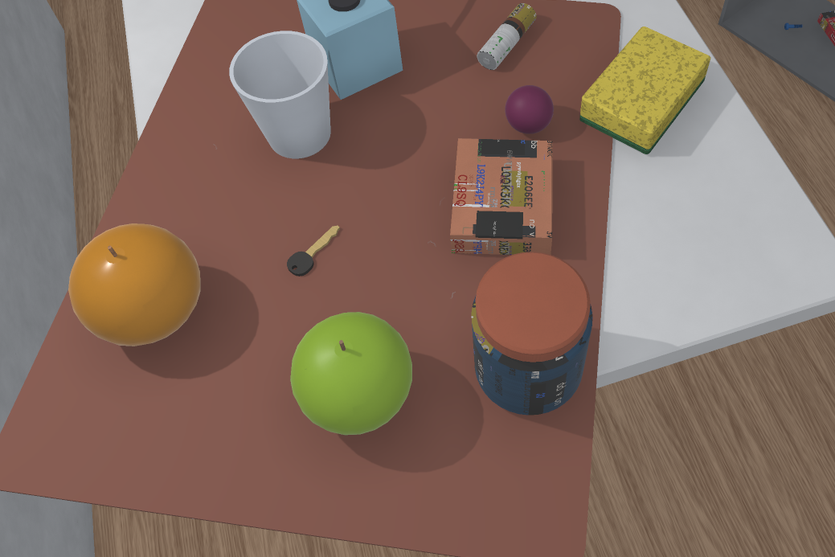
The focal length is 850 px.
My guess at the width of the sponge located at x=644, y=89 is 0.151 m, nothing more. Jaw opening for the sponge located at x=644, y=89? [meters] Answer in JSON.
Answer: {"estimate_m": 0.071}
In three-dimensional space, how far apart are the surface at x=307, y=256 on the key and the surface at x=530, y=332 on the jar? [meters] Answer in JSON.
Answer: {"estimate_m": 0.217}
